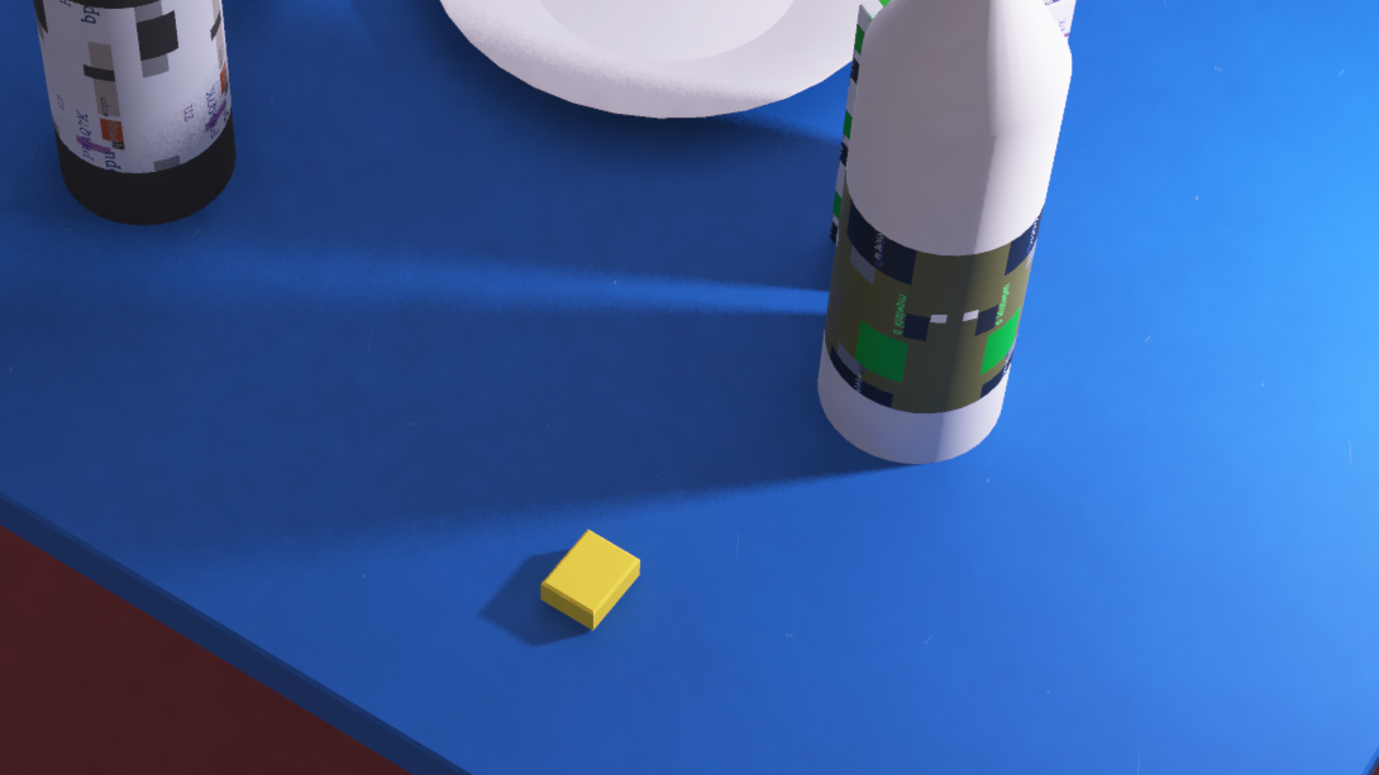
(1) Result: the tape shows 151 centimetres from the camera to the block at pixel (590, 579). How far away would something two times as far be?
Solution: 302 centimetres
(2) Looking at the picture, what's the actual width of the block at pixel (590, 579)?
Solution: 4 centimetres
